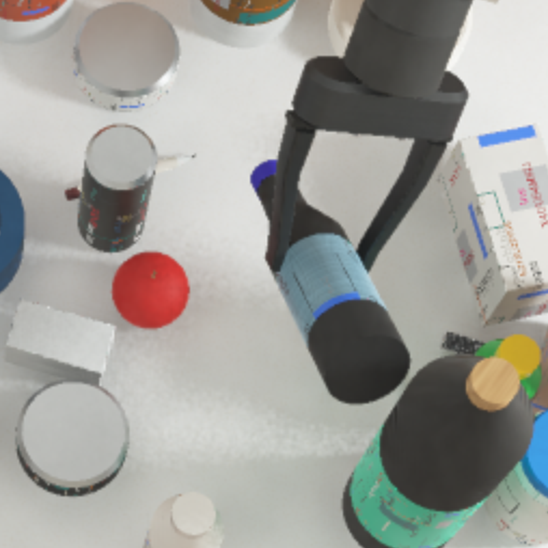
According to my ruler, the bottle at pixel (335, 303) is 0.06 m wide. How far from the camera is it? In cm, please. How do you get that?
Real size ≈ 6.0 cm (from the question)
Endpoints: (294, 317), (369, 279)
Size in the image = √((369 − 294)² + (317 − 279)²) = 84 px
Focal length ≈ 2120 px
Distance = focal length × real size / size in the image = 2120 × 6.0 / 84 = 151.4 cm
